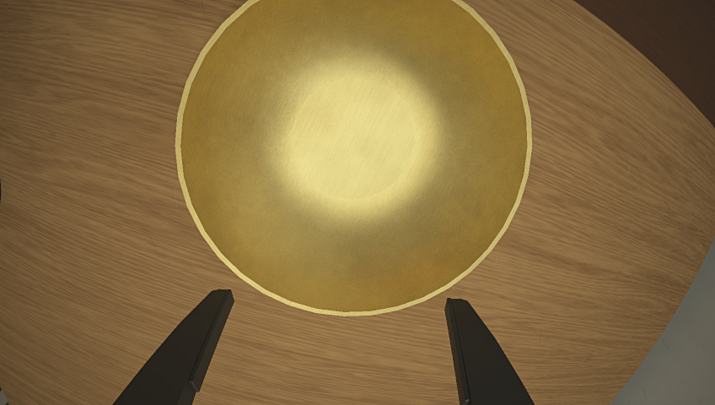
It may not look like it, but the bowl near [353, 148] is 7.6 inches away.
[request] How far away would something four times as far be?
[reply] 30.4 inches
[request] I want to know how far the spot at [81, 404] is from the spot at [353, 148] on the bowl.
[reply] 15.7 inches
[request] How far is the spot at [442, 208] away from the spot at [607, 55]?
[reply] 6.4 inches
